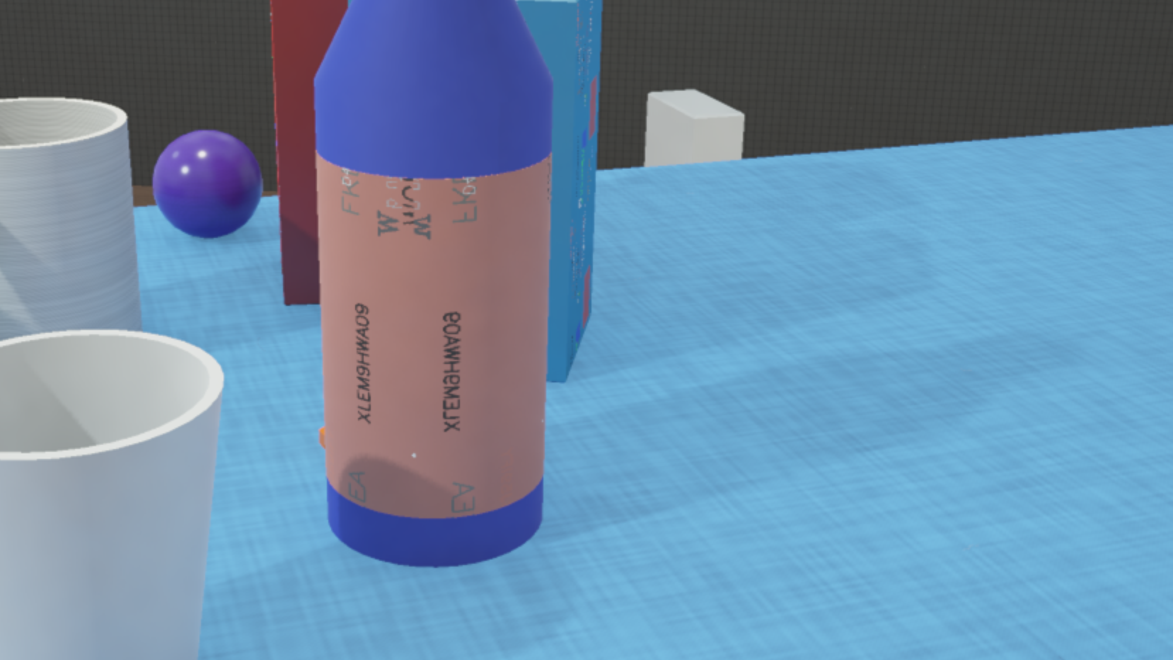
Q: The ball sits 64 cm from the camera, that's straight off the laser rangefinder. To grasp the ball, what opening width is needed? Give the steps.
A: Distance ≈ 64.0 cm (from the question)
Opposite edges: (153, 184), (261, 184)
Span in the image = 261 − 153 = 108 px
Focal length ≈ 1490 px
Physical span = distance × span in the image / focal length = 64.0 × 108 / 1490 = 4.6 cm
